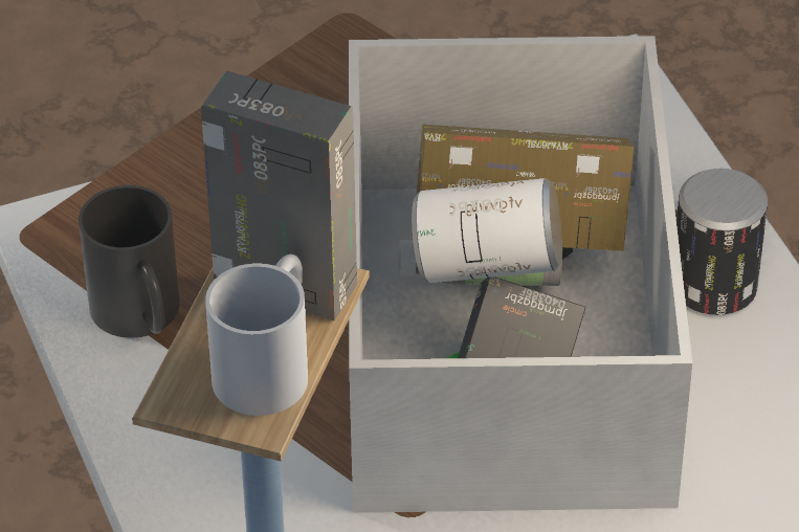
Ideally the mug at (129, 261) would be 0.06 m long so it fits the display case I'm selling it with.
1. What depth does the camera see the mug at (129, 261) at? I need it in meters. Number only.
2.34
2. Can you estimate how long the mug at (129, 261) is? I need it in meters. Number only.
0.13
